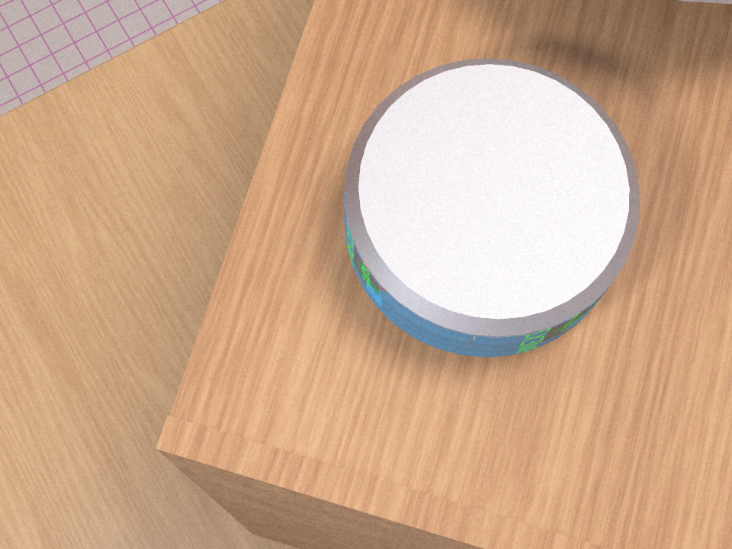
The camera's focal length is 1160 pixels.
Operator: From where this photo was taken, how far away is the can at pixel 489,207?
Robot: Approximately 32.9 cm.
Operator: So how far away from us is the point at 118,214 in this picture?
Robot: Approximately 74.2 cm.
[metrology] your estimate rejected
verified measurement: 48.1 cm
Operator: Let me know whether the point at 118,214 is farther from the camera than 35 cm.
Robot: Yes.
